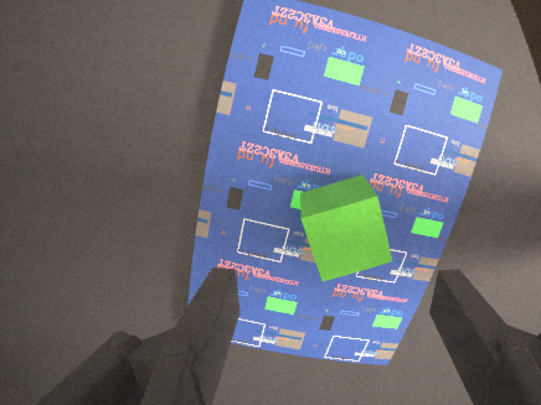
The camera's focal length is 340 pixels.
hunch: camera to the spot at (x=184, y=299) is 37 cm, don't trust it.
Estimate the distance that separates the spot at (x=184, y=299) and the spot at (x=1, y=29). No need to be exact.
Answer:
28 cm
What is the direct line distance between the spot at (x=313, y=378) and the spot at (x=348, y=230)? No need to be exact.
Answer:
19 cm
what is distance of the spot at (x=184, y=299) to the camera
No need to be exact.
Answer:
27 cm
